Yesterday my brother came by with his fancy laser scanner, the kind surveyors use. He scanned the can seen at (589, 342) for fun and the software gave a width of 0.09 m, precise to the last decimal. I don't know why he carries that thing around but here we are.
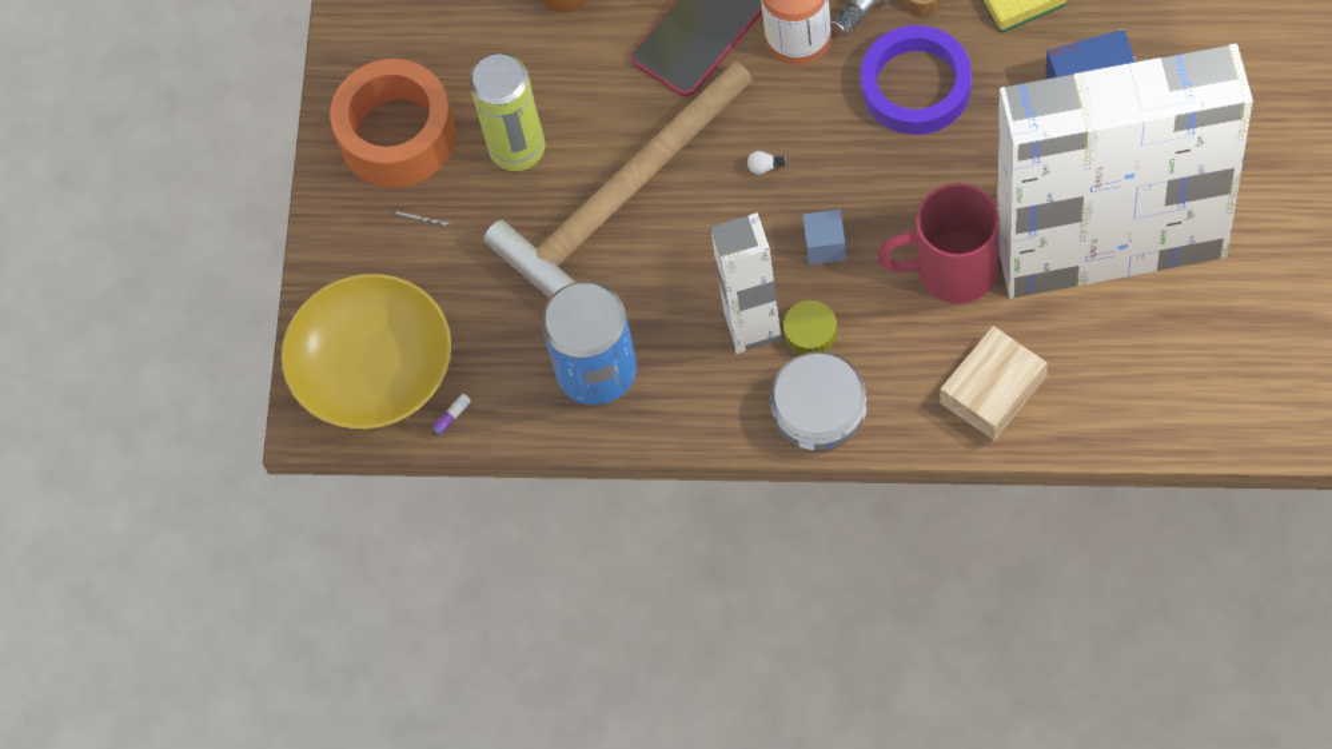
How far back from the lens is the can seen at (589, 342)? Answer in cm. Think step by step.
True size = 9.0 cm (from the question)
Edge pixels: (548, 353), (628, 333)
Size in the image = √((628 − 548)² + (353 − 333)²) = 82 px
Focal length ≈ 3220 px
Depth = focal length × true size ÷ size in the image = 3220 × 9.0 ÷ 82 = 353.4 cm
